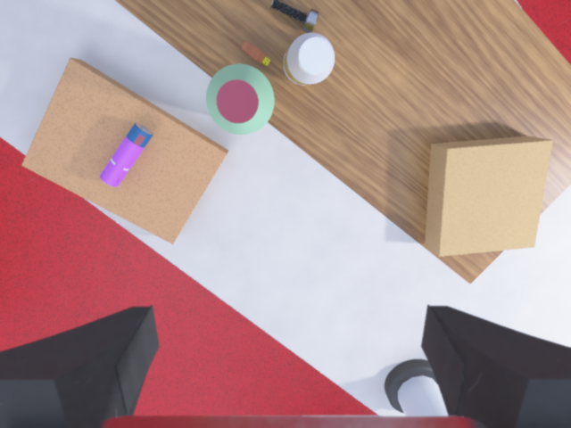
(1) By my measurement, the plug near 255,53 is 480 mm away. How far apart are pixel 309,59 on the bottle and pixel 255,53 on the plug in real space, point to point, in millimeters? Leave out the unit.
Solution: 121
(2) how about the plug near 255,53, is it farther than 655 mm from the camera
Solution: no
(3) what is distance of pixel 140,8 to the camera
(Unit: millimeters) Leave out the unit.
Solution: 461
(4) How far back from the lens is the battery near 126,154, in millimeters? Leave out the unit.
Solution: 461
